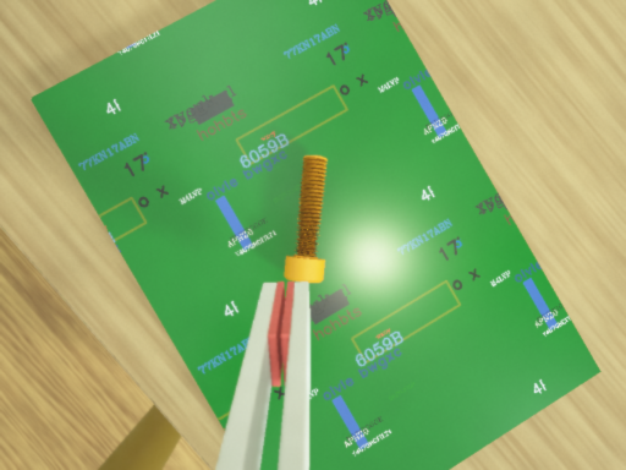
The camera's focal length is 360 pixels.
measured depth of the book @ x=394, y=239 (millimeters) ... 151
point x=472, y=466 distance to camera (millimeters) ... 161
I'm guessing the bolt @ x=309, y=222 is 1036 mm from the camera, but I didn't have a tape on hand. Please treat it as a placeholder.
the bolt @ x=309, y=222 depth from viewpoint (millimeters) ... 136
